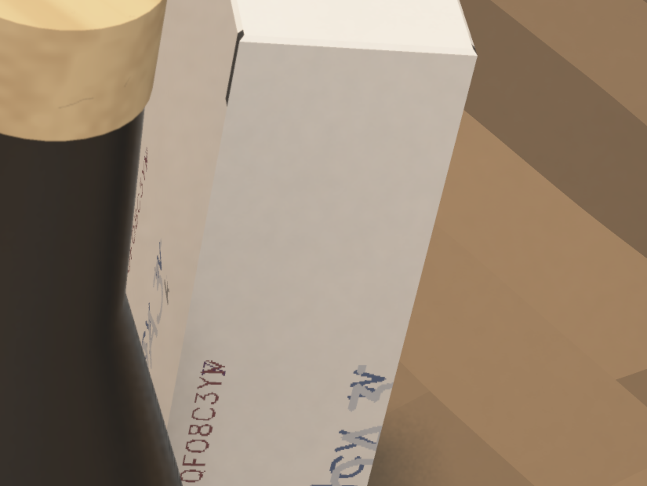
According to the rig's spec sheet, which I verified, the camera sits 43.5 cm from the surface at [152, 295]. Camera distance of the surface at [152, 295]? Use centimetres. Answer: 43.5cm.
